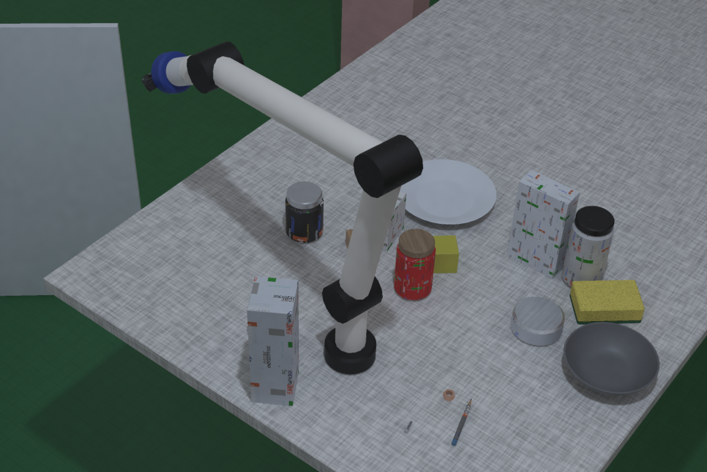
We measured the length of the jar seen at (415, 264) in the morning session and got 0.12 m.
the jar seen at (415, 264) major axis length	0.12 m
